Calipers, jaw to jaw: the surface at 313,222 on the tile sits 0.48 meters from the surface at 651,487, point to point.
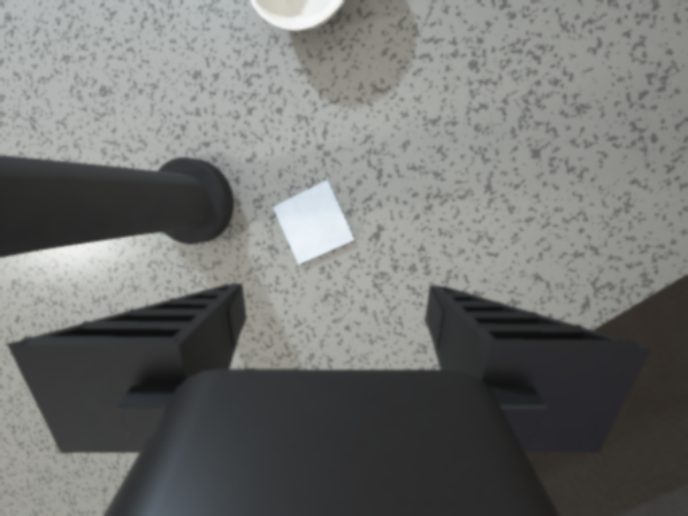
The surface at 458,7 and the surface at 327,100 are 0.121 meters apart.
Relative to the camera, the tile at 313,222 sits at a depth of 0.302 meters.
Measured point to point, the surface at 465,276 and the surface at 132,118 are 0.353 meters apart.
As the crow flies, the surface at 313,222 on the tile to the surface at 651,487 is 0.48 meters.
